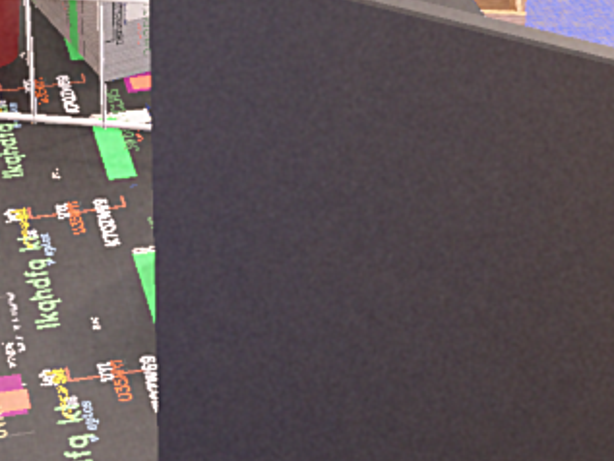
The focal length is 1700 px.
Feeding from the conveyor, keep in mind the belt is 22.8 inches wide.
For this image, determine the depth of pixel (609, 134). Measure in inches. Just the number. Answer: 16.9
